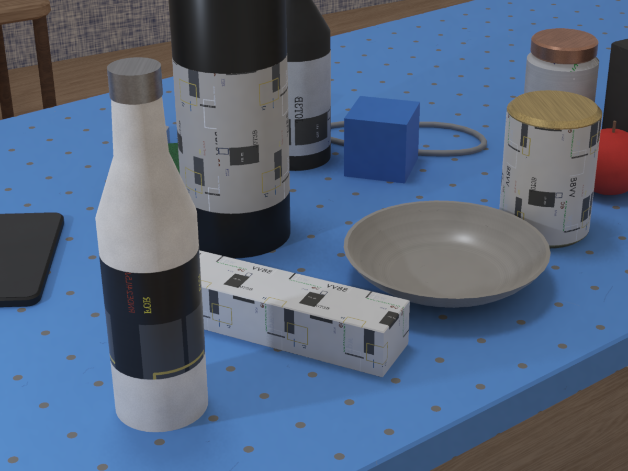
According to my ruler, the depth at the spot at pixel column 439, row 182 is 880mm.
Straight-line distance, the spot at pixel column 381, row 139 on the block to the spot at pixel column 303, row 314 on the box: 241mm.
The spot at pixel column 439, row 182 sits 880mm from the camera.
